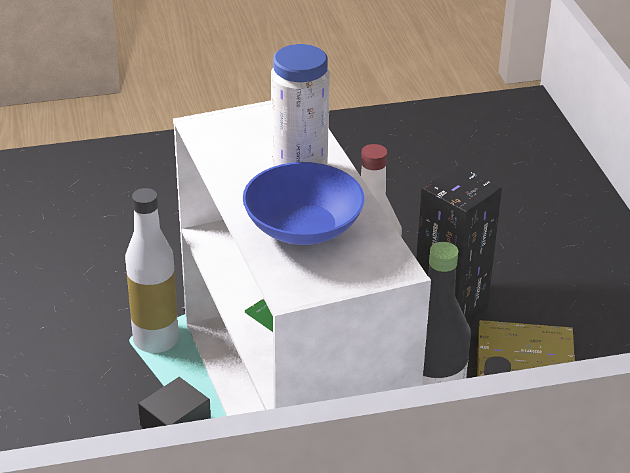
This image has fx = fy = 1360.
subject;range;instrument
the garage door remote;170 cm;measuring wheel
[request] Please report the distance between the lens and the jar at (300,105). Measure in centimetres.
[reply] 143 cm
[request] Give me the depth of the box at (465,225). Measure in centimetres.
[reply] 169.3 cm
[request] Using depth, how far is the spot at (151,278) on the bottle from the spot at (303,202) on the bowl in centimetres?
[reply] 30 cm
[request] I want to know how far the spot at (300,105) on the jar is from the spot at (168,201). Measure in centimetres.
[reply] 63.4 cm
